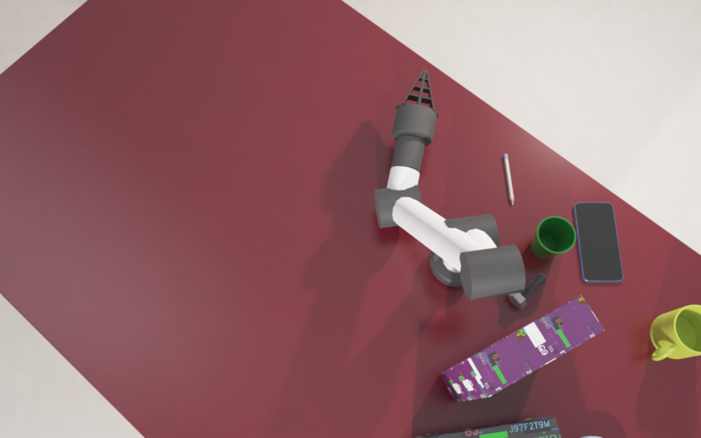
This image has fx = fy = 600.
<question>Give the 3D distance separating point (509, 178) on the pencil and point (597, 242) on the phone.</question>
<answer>Straight line: 8.3 inches.</answer>
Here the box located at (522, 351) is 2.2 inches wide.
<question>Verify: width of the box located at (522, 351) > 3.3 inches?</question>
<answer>no</answer>
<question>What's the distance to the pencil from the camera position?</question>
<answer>Depth: 46.1 inches.</answer>
